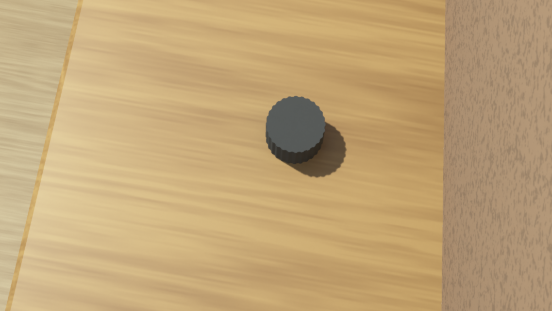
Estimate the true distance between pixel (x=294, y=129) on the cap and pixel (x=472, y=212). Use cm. 6.9
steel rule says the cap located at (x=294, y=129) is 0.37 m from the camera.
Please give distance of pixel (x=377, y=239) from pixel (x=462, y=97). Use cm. 5.3
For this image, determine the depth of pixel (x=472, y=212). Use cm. 32.2
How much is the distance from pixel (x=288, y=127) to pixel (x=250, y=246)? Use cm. 3.7
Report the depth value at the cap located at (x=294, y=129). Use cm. 37
